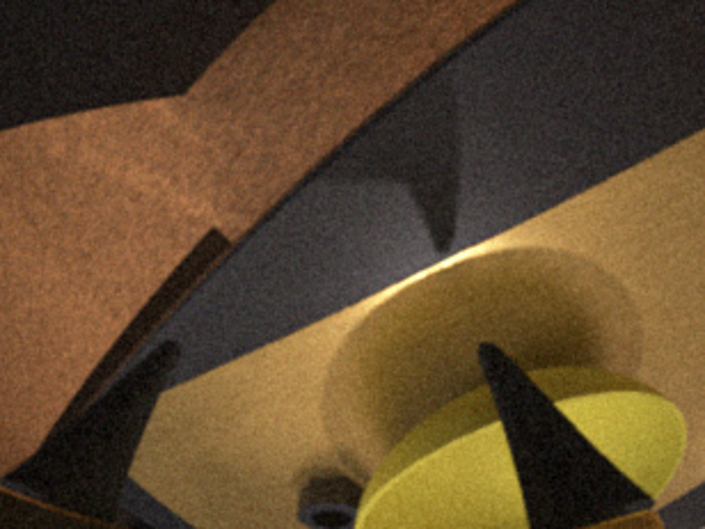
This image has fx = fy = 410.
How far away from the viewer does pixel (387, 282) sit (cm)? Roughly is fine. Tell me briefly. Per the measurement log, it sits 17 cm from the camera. The camera is separated from pixel (387, 282) by 17 cm.
